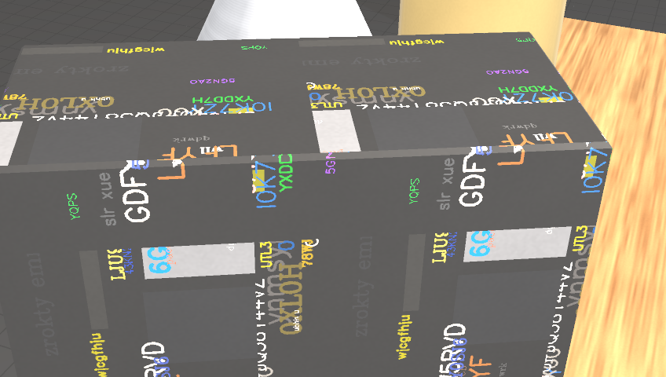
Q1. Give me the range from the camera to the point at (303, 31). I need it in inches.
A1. 8

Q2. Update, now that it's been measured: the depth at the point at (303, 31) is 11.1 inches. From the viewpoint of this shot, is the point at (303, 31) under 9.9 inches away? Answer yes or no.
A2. No

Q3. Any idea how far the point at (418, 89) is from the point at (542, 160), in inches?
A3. 1.4

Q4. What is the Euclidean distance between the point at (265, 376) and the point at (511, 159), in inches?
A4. 3.1

